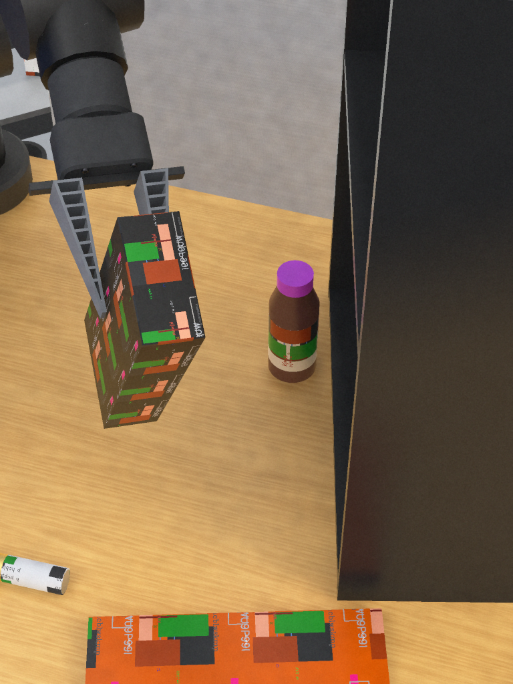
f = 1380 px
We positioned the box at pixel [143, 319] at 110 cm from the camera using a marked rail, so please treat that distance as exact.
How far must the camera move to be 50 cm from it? 60 cm
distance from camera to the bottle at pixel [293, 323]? About 151.6 cm
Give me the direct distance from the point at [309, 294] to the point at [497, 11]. About 66.8 cm
